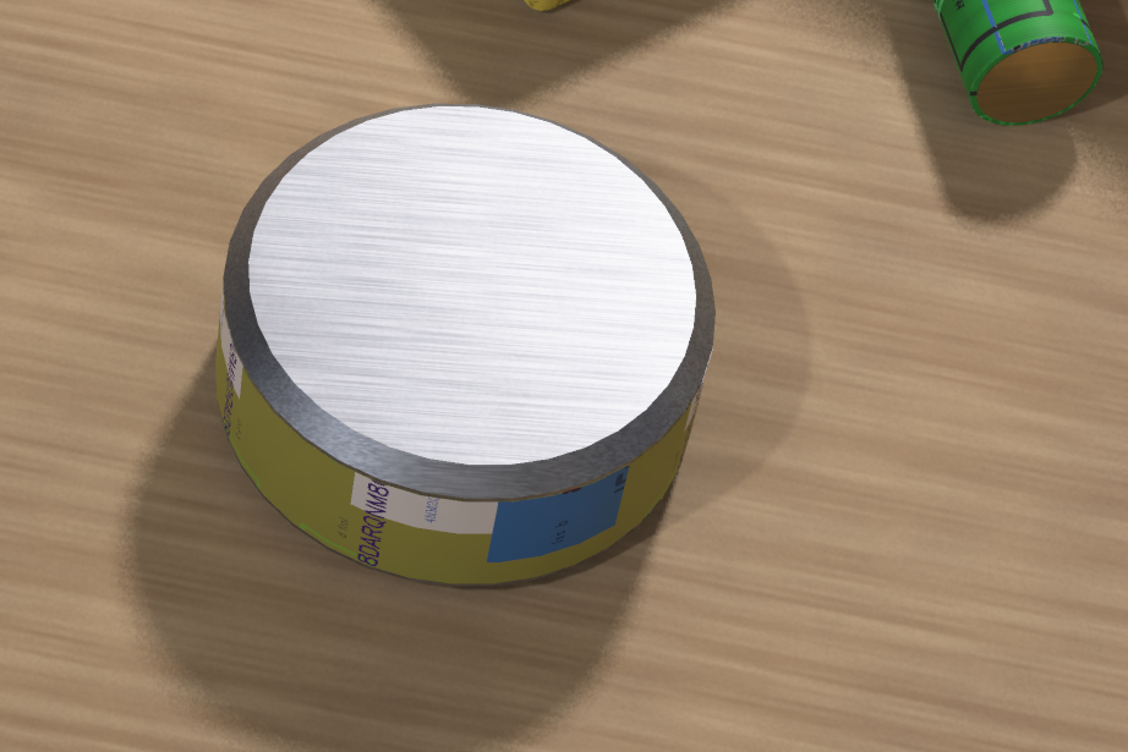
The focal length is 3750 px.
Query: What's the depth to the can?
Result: 634 mm
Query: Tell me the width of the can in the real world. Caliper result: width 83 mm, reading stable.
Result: 83 mm
